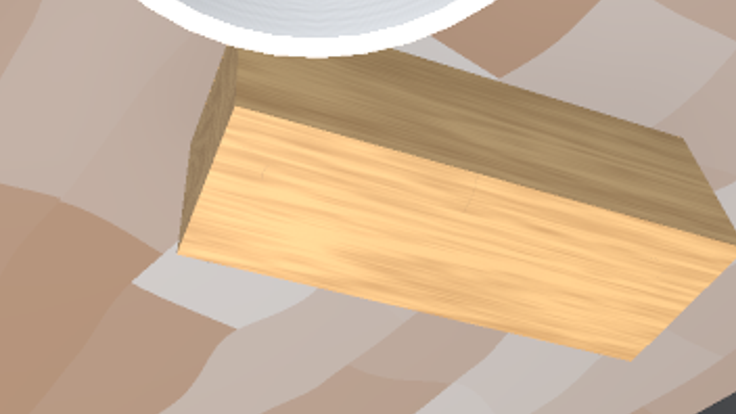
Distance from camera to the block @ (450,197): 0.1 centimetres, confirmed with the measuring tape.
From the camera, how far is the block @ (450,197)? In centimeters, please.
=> I think there's been a mix-up: it looks like 21.3 centimetres, not 0.1 centimetres.
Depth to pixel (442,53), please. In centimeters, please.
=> 23.8 centimetres
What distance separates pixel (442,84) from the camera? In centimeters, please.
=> 23.2 centimetres
